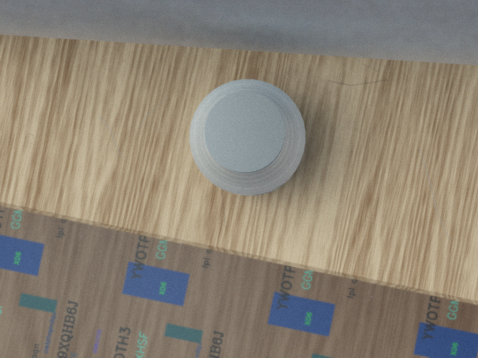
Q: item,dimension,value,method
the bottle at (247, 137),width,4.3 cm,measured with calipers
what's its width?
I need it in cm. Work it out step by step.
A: Actual span: about 4.3 cm (as stated)
No estimate is needed, so the answer is 4.3 cm.
